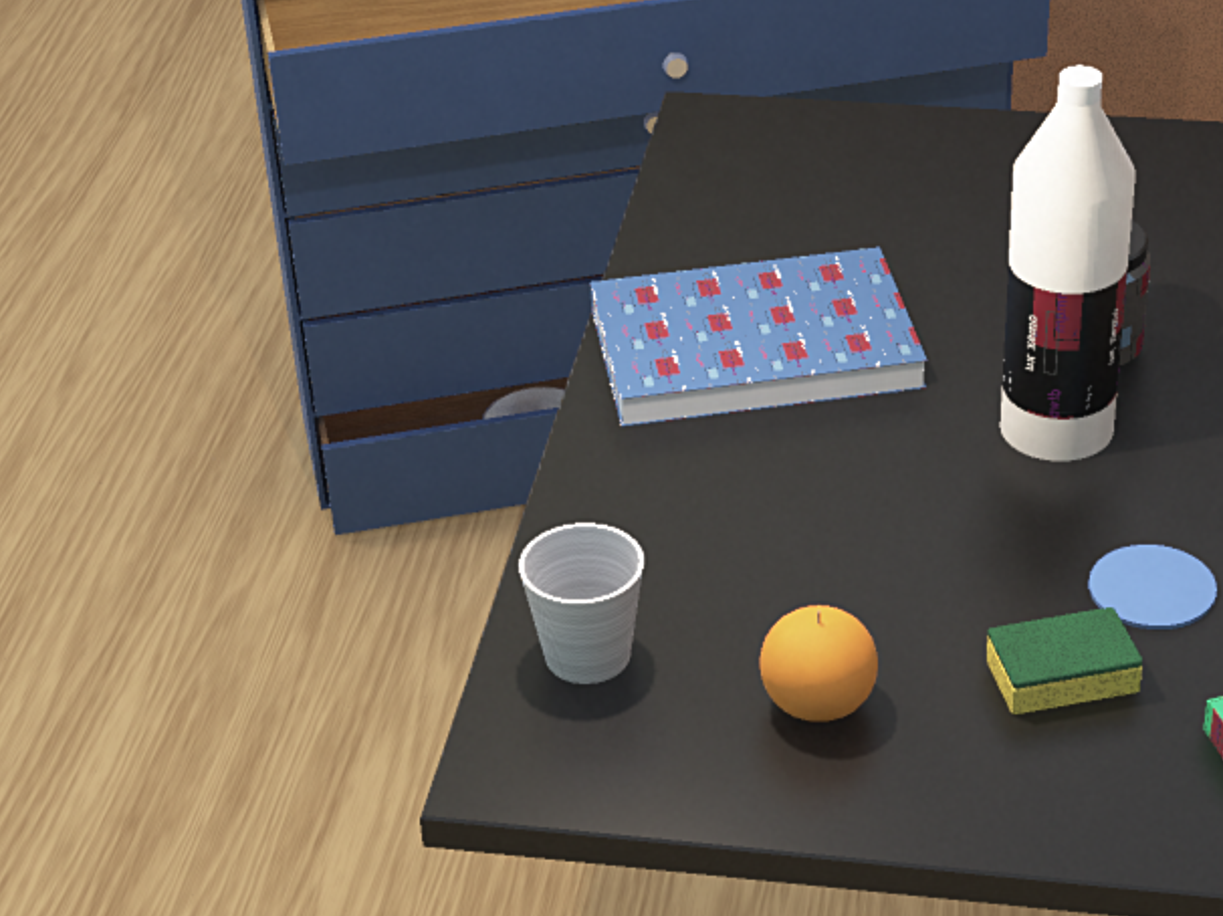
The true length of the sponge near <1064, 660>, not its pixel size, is 10 centimeters.
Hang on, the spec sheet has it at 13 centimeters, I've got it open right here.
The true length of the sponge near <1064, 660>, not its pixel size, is 13 centimeters.
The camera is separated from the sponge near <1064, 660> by 242 centimeters.
